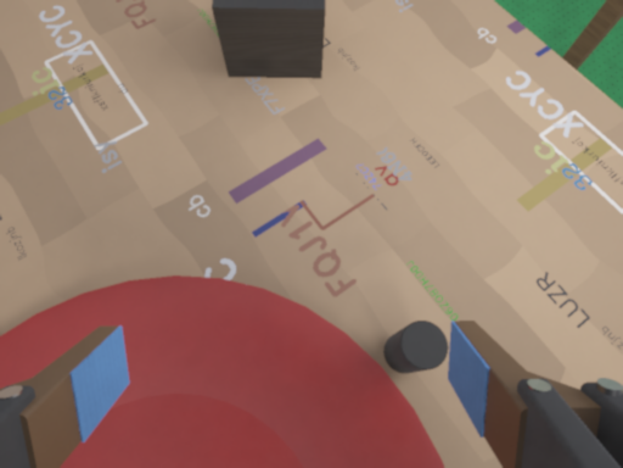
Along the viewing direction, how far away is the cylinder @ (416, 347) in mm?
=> About 171 mm.
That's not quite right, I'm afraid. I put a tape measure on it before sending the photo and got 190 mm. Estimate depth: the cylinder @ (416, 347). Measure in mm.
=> 190 mm.
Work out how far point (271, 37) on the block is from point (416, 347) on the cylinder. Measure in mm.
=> About 214 mm.
